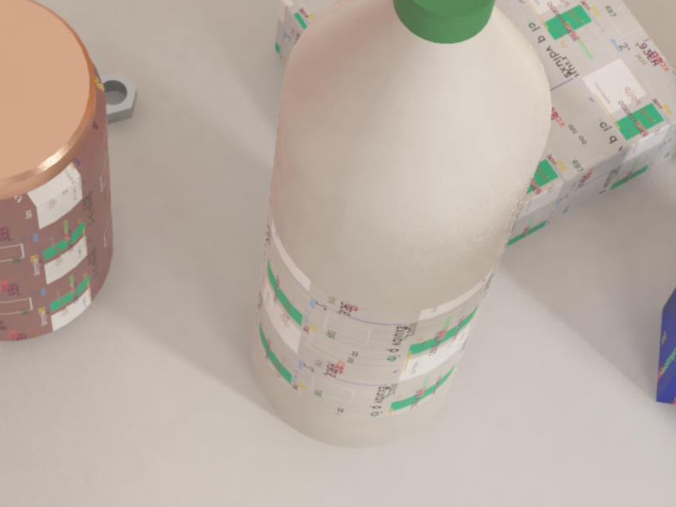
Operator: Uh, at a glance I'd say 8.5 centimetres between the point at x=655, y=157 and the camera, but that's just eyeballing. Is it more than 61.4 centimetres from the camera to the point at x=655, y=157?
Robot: yes
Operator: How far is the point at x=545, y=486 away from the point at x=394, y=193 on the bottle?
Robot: About 25.8 centimetres.
